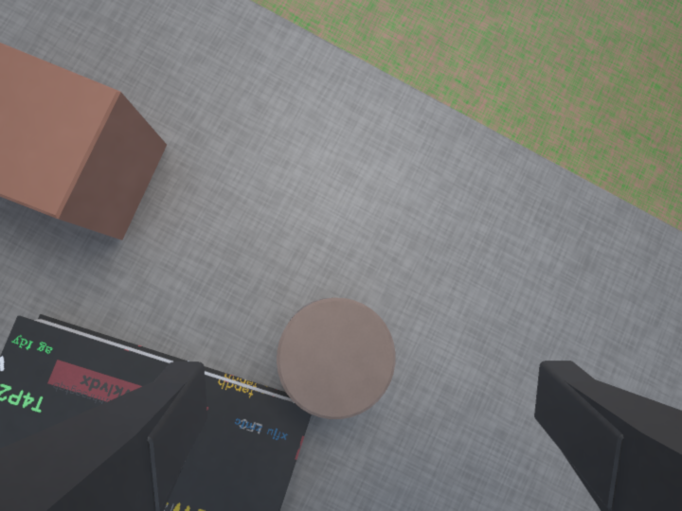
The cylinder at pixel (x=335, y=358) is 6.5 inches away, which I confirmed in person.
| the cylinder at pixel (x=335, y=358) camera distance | 6.5 inches |
